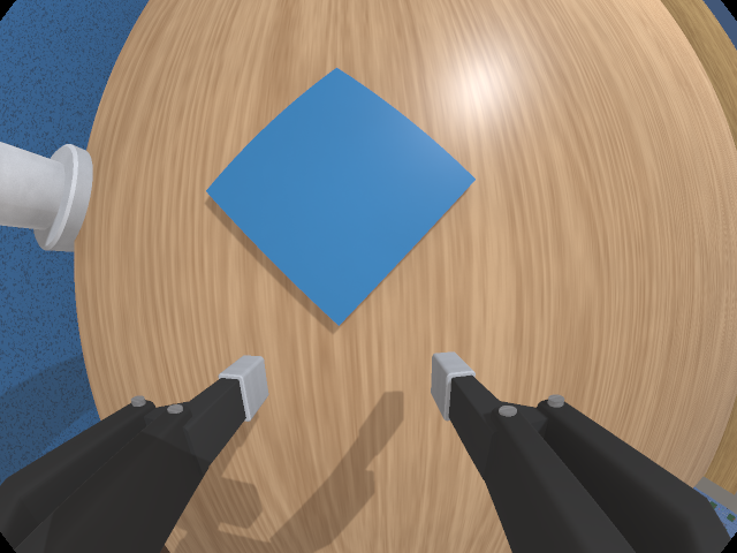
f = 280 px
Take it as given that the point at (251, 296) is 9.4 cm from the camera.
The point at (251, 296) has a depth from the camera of 9.4 cm.
